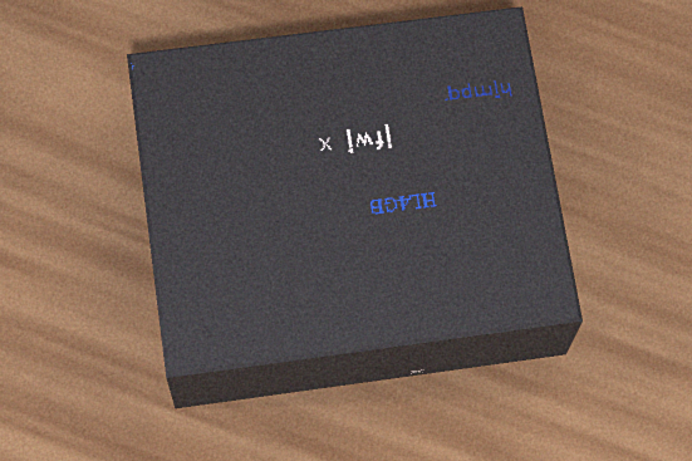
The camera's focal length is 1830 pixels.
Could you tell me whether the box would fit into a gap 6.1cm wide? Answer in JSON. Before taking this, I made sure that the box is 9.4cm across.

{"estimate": false}

